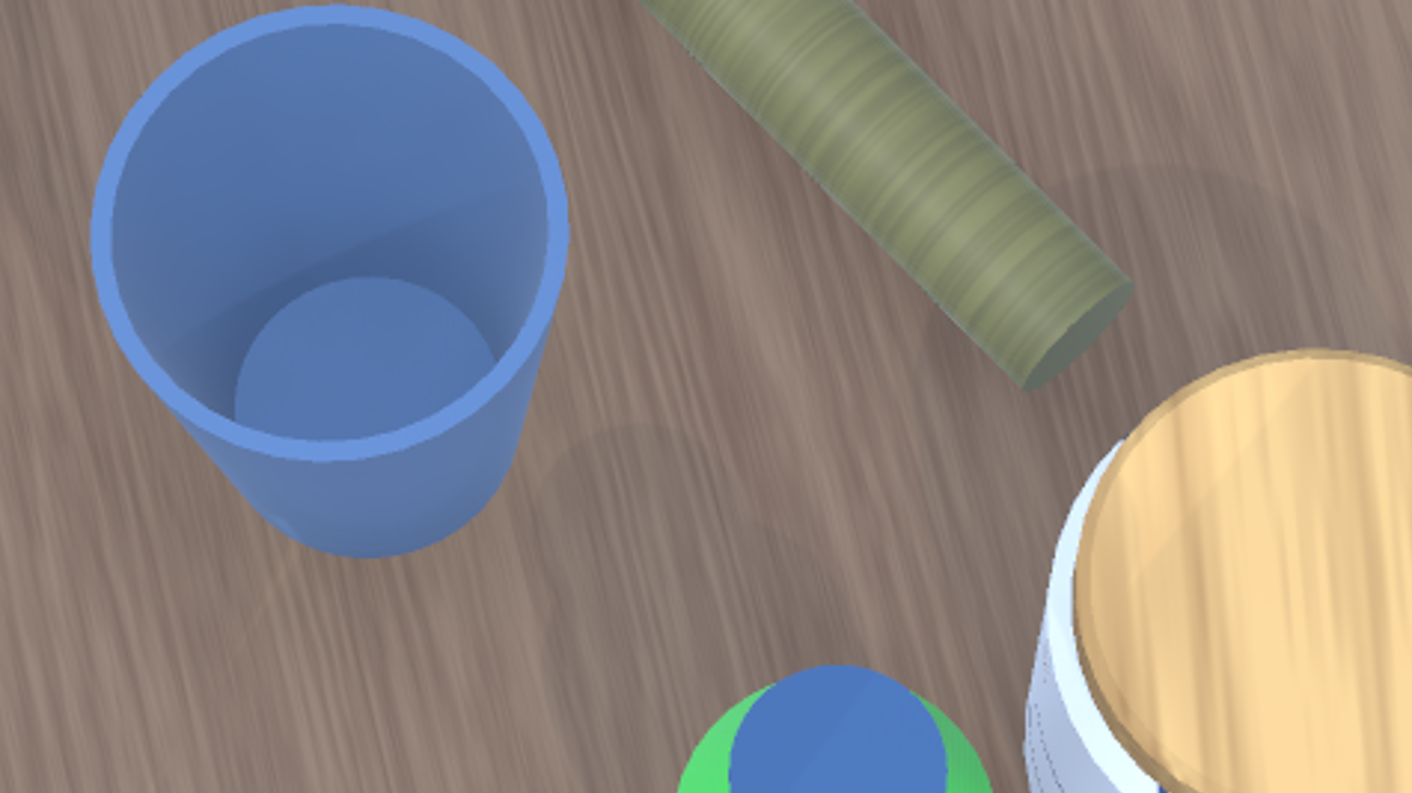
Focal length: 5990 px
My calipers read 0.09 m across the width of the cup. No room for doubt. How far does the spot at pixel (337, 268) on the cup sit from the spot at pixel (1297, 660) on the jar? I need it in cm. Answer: 25.2cm
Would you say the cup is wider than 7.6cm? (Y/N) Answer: Y
